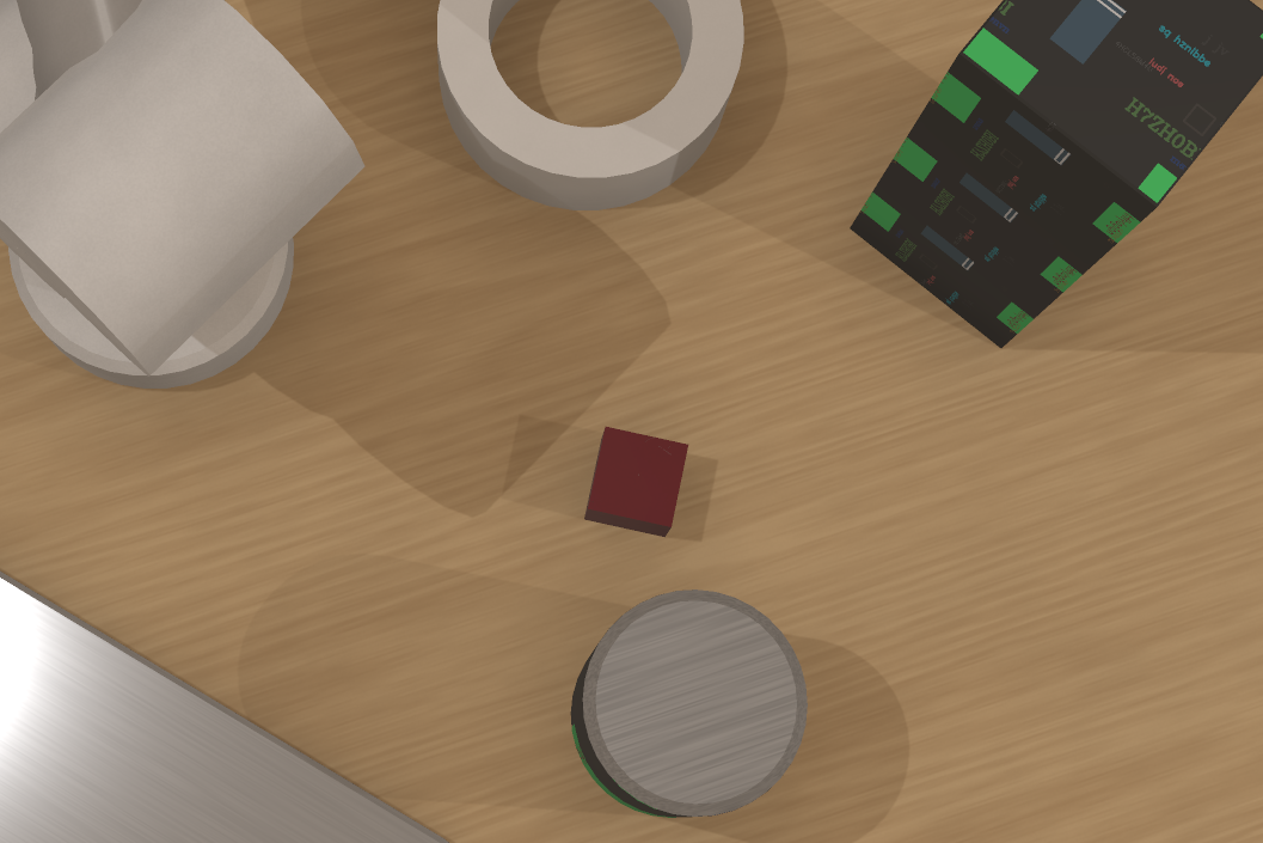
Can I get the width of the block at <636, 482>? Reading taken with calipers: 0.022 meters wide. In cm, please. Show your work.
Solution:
Real size: about 2.2 cm (your figure)
So the width is 2.2 cm.
